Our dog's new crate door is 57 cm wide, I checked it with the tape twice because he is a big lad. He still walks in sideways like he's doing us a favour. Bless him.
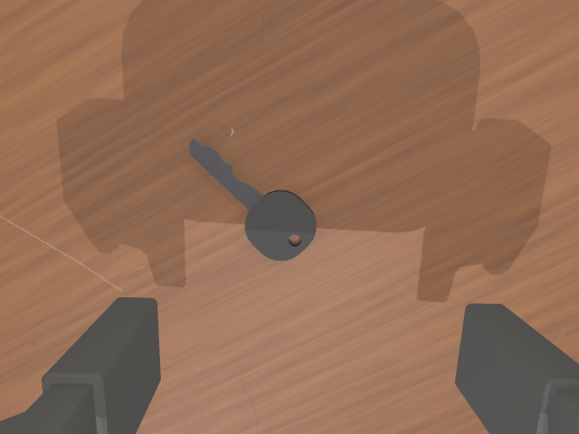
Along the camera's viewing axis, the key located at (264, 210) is 12.4 cm out.
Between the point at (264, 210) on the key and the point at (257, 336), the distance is 4.6 cm.
